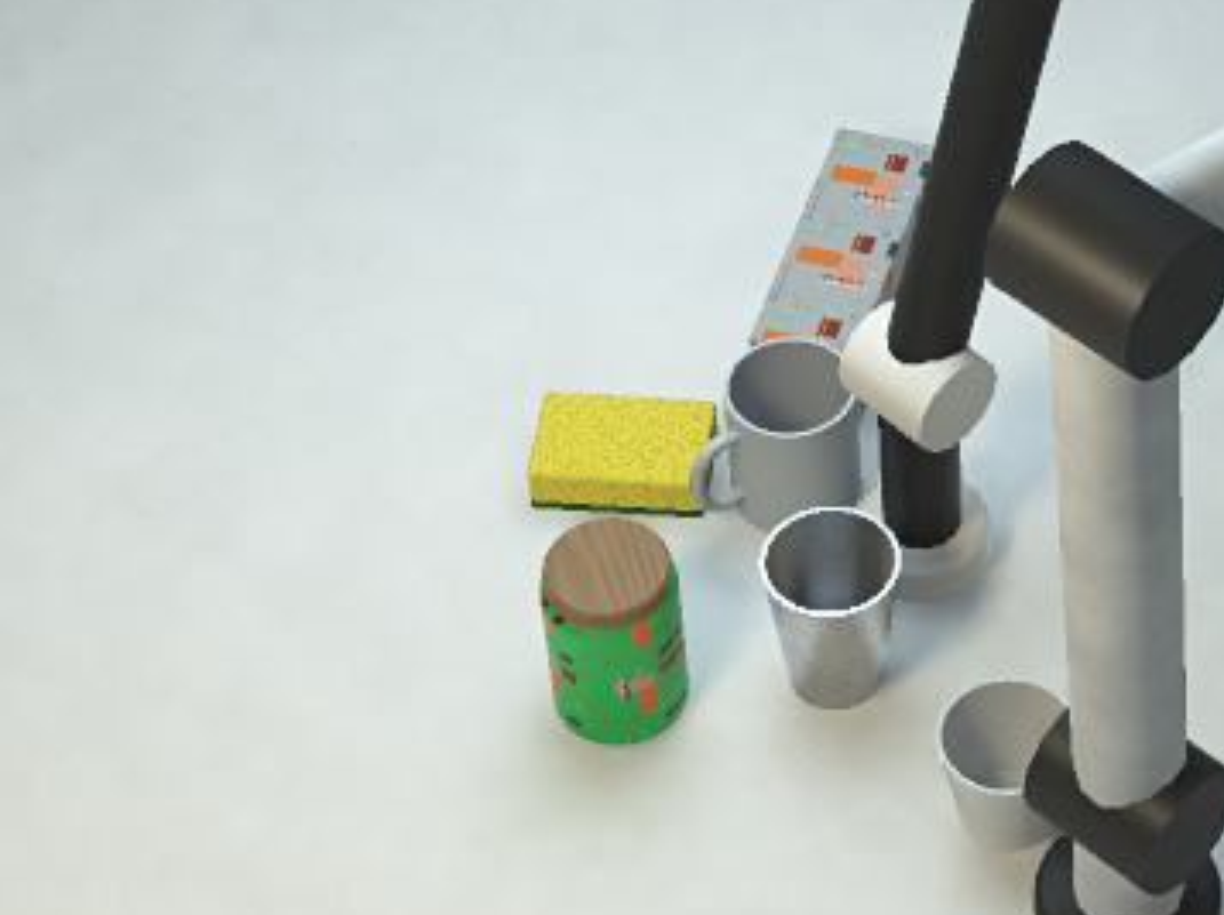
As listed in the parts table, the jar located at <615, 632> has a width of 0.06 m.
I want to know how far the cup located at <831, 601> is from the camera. Depth: 1.87 m.
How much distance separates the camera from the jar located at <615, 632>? Depth: 1.79 m.
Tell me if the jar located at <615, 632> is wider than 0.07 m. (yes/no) no
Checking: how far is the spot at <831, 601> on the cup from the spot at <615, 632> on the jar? Straight line: 0.12 m.
